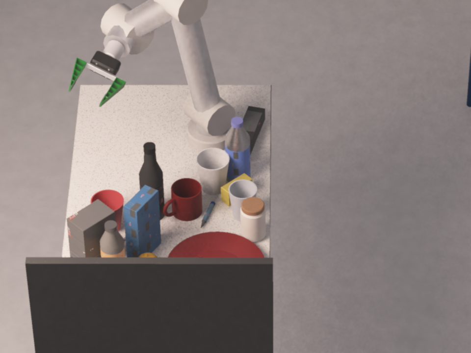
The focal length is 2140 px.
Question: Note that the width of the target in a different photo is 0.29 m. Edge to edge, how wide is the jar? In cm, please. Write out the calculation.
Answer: Depth ≈ 530.9 cm
Endpoints: (240, 219), (265, 219)
Span in the image = 265 - 240 = 25 px
True span = depth * span in the image / focal length = 530.9 * 25 / 2140 = 6.2 cm
